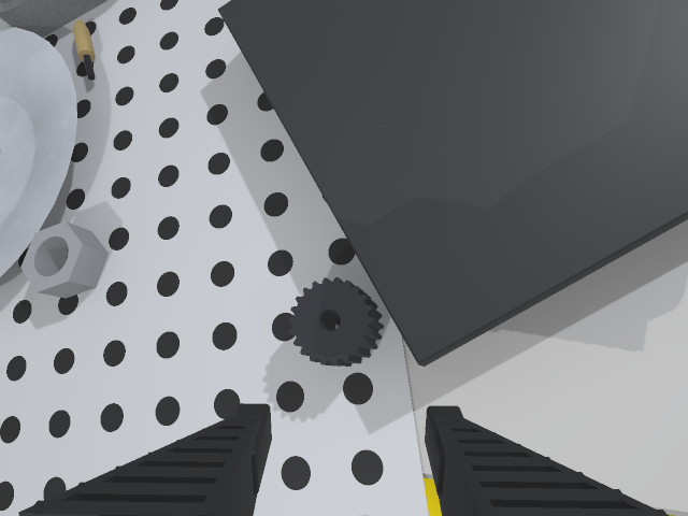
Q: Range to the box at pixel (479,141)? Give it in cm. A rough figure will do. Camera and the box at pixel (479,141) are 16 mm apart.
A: That 16 mm doesn't fit this picture. I'd estimate 16 centimetres.
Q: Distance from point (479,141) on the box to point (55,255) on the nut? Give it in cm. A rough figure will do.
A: About 21 centimetres, straight-line.
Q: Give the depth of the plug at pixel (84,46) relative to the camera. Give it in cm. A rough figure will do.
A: Looks like 26 centimetres.
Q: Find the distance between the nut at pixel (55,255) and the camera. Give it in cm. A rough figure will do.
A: Looks like 23 centimetres.
